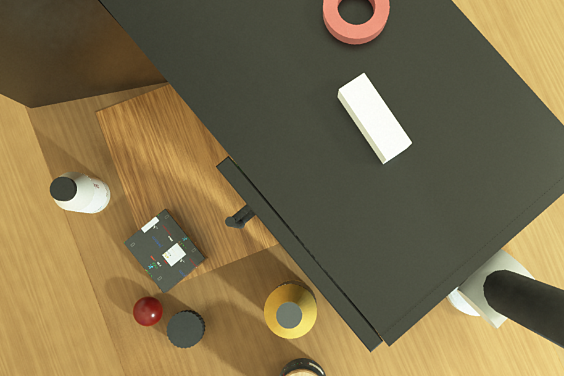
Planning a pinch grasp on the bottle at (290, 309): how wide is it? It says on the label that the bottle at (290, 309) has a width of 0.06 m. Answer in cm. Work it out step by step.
Actual size = 6.0 cm (given)
There's nothing to calculate: the width is 6.0 cm.
